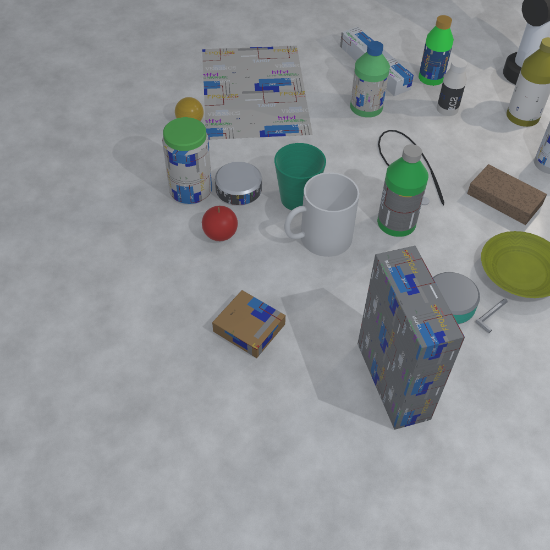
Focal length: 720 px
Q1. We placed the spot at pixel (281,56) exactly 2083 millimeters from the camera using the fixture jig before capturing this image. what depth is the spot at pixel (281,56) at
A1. 2083 millimeters

